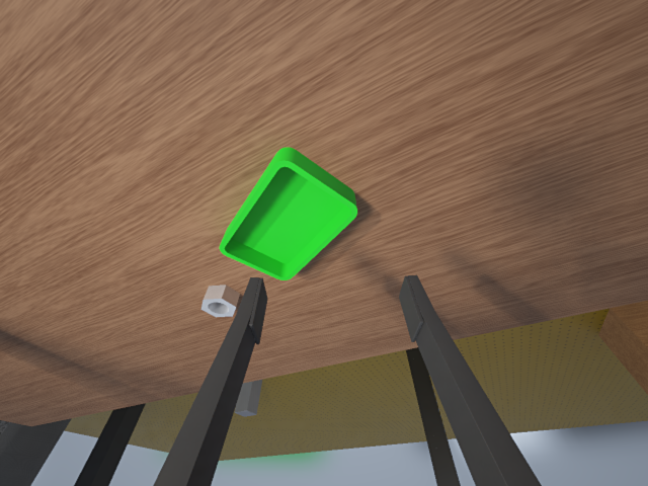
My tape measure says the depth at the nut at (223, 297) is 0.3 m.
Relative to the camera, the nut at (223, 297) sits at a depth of 0.3 m.
